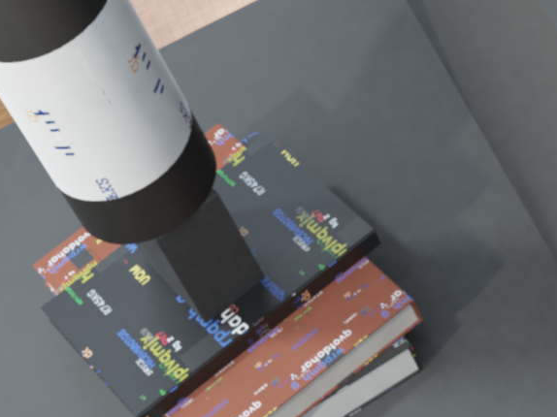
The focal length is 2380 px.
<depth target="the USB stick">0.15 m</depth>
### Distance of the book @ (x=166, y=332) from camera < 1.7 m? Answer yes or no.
Yes

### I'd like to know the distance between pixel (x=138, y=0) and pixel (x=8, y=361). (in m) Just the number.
1.4

